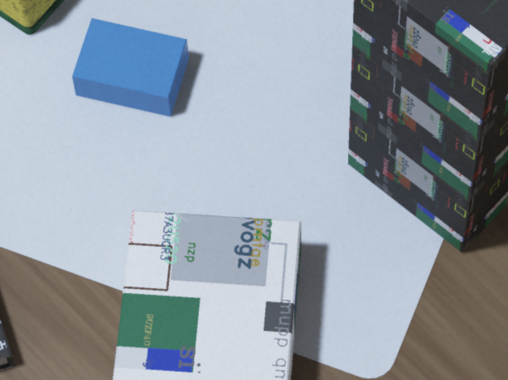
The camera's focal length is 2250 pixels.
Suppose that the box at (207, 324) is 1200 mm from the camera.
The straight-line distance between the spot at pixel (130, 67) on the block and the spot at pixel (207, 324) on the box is 171 mm.
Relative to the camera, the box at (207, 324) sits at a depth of 1200 mm.
